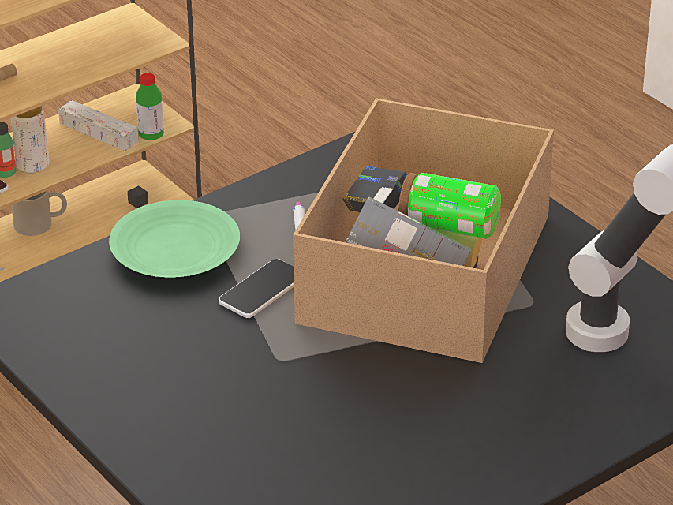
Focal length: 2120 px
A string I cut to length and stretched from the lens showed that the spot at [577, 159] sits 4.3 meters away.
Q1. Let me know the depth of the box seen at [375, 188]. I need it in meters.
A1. 2.99 meters

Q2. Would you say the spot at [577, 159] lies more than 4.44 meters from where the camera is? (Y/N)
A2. N

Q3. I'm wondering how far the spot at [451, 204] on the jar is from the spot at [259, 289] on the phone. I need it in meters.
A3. 0.31 meters

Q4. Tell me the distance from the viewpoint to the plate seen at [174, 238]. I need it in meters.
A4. 3.12 meters

